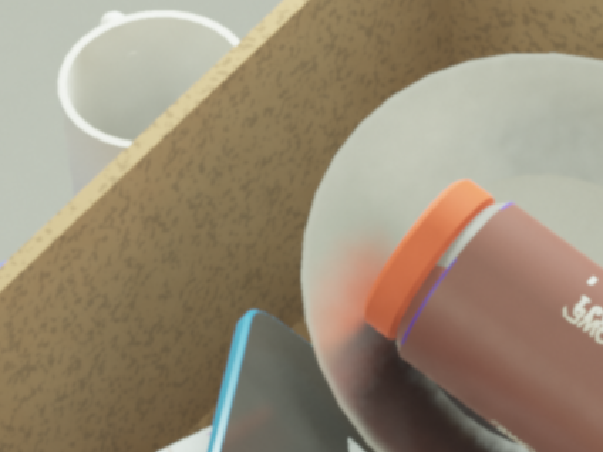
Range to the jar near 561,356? 1.51 m.
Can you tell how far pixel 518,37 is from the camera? 1.74 m.
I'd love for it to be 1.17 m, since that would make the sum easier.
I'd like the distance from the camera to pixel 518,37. 1.74 m.
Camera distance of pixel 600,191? 1.63 m.
